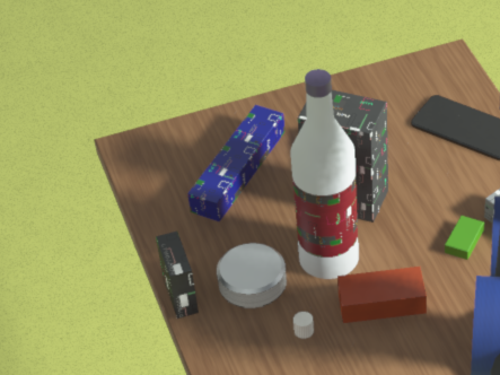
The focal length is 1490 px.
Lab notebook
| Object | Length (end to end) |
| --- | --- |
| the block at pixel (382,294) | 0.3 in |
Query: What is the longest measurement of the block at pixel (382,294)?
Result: About 0.3 feet, going by the photo. Is 0.3 in a typo?
